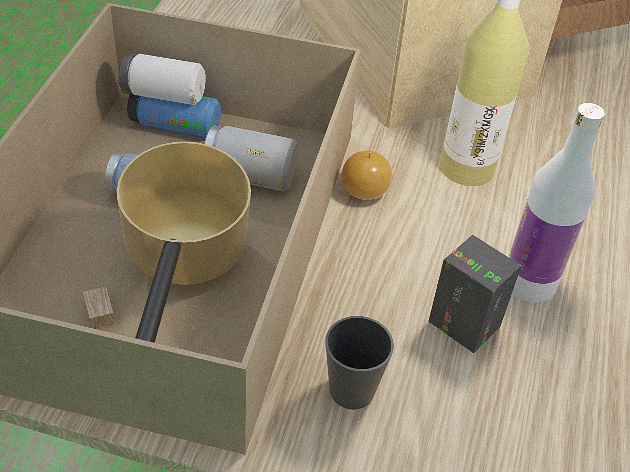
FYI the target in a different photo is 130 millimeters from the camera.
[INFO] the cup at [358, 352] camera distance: 1059 millimeters
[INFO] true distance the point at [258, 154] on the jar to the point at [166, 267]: 296 millimeters
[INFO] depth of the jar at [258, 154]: 1252 millimeters
